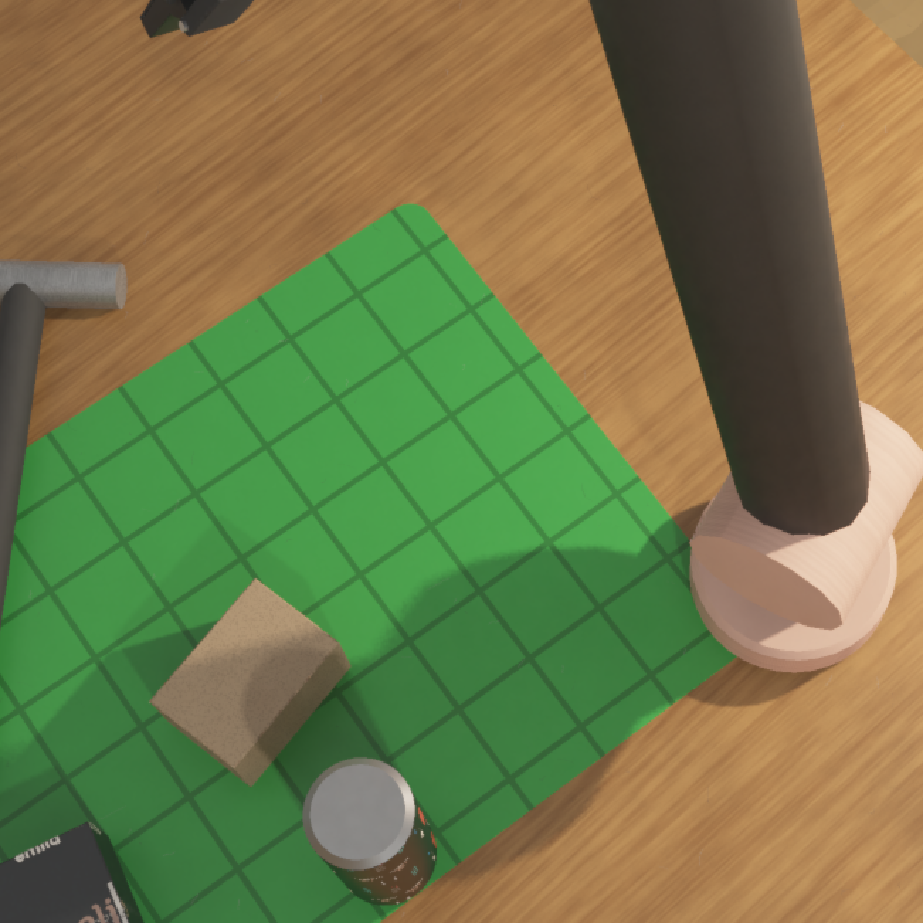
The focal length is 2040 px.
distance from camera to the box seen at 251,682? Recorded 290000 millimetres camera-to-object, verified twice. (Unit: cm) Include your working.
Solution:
290000 millimetres can't be right, so I'll go by the picture.
Actual size: about 8.5 cm
Opposite edges: (199, 745), (304, 617)
Apparent size = sqrt((304 - 199)^2 + (745 - 617)^2) = 166 px
Distance = focal length * actual size / apparent size = 2040 * 8.5 / 166 = 104.5 cm
